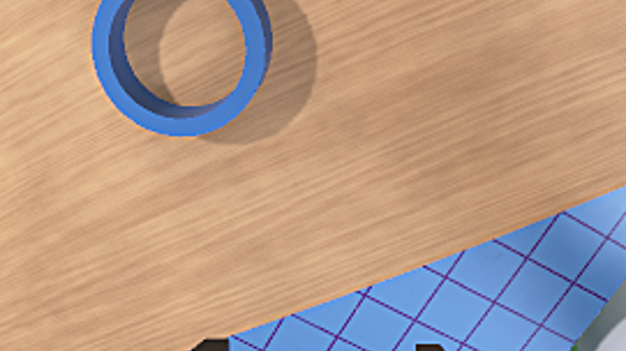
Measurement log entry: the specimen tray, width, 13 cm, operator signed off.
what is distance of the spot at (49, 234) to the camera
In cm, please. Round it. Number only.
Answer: 46
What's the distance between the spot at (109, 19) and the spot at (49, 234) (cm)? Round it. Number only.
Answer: 16
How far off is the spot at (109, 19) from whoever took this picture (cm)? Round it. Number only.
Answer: 38
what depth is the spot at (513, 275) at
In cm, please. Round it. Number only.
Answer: 43
